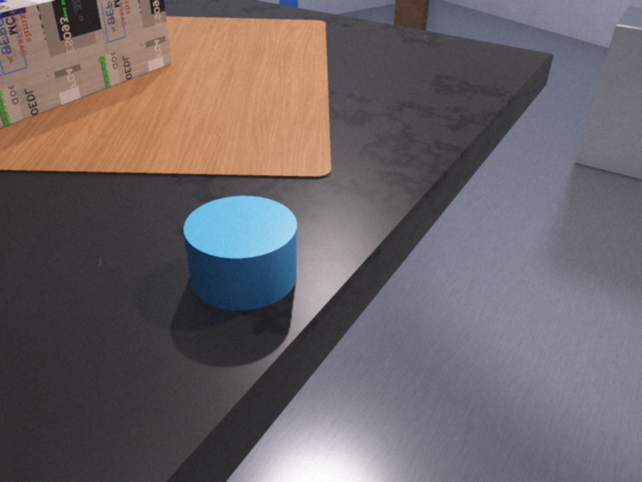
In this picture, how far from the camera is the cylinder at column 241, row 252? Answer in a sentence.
The range from the camera to the cylinder at column 241, row 252 is 21 cm.
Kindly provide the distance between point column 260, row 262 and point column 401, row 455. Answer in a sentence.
Going straight from point column 260, row 262 to point column 401, row 455 covers 90 cm.
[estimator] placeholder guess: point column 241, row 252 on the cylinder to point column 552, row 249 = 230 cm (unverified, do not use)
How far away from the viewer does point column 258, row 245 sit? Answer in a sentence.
Point column 258, row 245 has a depth from the camera of 22 cm.
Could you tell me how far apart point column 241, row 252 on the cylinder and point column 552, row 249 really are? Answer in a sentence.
A string stretched from point column 241, row 252 on the cylinder to point column 552, row 249 would measure 146 cm.
